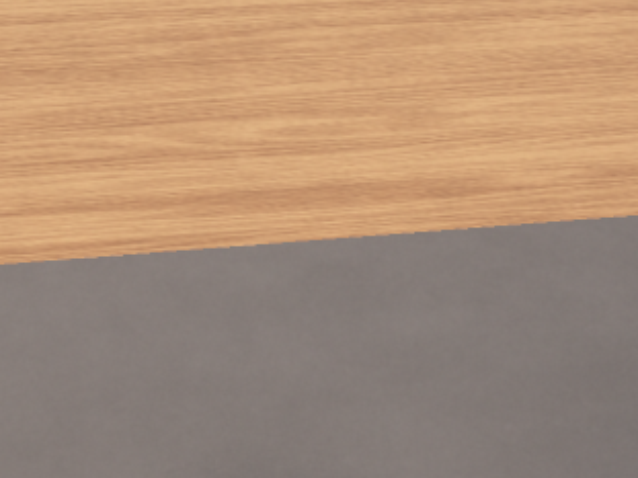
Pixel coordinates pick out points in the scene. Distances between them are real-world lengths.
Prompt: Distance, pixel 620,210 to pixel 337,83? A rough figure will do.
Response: around 54 cm

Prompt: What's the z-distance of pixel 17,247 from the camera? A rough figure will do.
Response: around 253 cm

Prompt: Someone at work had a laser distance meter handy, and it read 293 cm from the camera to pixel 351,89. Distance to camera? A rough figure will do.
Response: 293 cm

